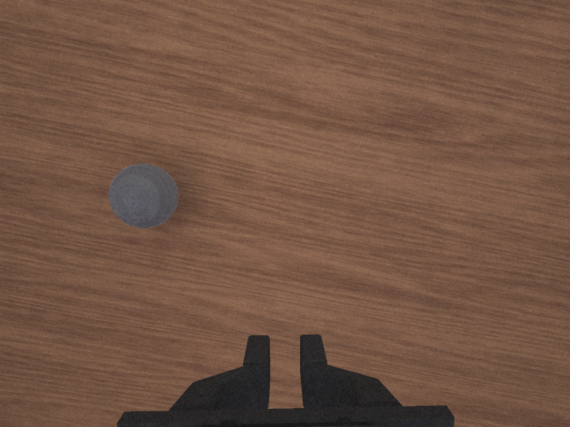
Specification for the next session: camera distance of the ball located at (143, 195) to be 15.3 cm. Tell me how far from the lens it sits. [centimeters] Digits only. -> 19.1
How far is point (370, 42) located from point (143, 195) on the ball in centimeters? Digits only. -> 16.6
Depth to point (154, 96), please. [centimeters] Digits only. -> 21.7
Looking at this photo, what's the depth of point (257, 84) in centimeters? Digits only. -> 21.6
